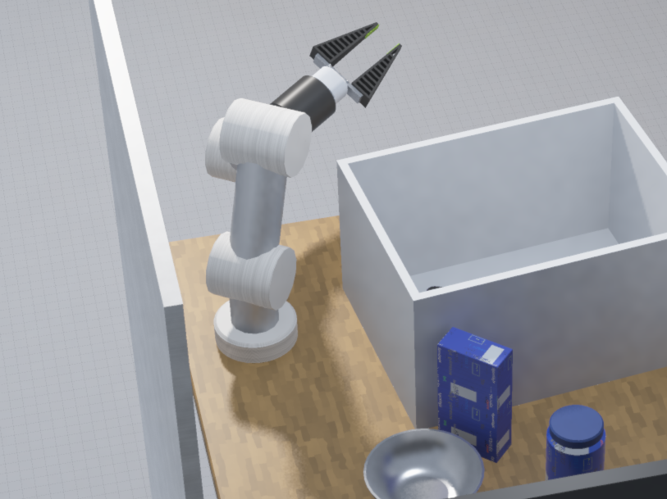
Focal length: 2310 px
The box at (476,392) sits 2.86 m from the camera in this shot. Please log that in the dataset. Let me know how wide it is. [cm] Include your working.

Distance = 286.0 cm (your figure)
Opposite edges: (438, 394), (511, 394)
Span in the image = 511 - 438 = 73 px
Real span = distance * span in the image / focal length = 286.0 * 73 / 2310 = 9.0 cm
